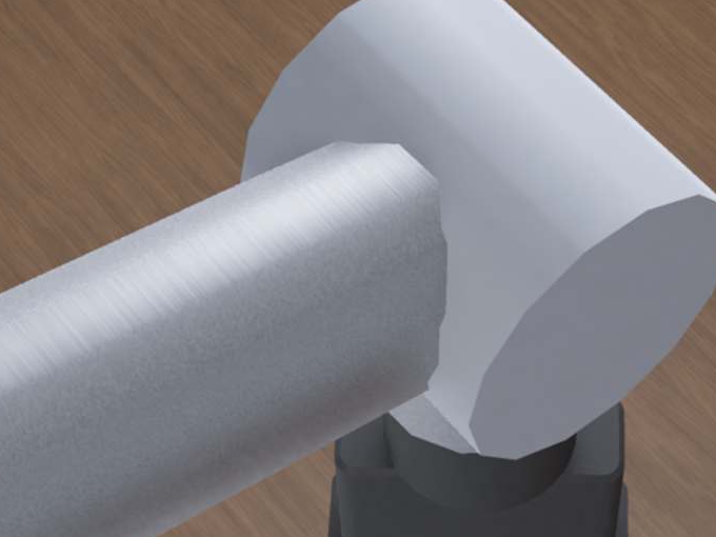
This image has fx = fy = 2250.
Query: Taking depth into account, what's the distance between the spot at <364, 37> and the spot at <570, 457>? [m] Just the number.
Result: 0.17
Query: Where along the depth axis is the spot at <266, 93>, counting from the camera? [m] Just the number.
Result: 2.29
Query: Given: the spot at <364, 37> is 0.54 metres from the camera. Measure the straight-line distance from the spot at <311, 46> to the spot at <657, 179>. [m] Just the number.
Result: 0.09
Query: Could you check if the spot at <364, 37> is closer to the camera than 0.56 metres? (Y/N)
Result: Y.
